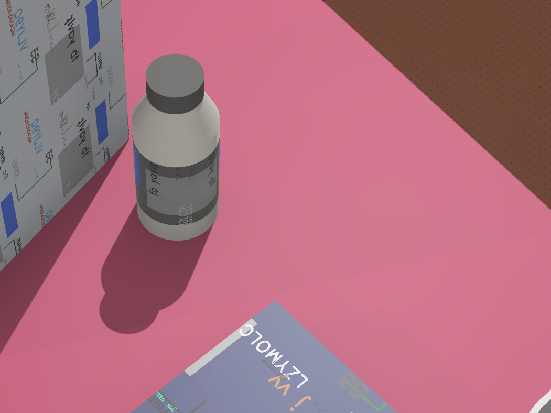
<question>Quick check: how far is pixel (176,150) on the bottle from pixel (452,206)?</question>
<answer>7.1 inches</answer>
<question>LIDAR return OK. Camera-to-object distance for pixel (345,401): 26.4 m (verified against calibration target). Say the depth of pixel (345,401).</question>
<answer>Roughly 26.4 inches. The 26.4 m figure must have the wrong number or unit.</answer>
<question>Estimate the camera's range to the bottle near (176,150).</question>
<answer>27.4 inches.</answer>
